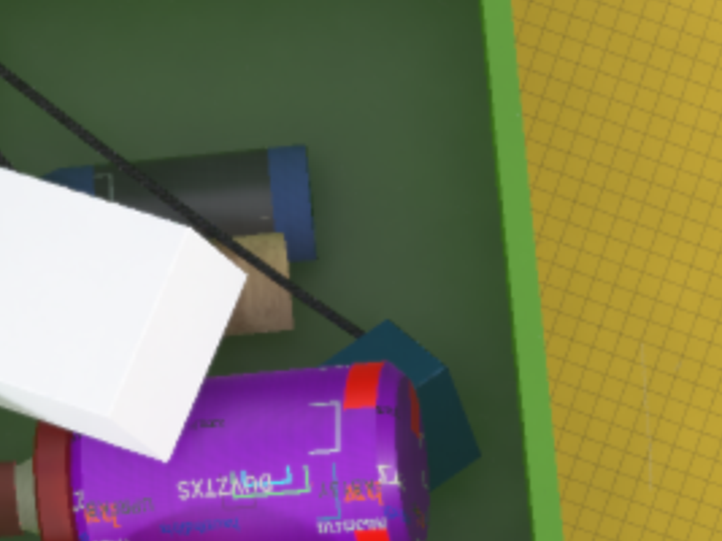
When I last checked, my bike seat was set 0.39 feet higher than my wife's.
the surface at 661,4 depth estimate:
9.4 feet
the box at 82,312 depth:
8.6 feet
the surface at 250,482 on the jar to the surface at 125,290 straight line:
0.3 feet
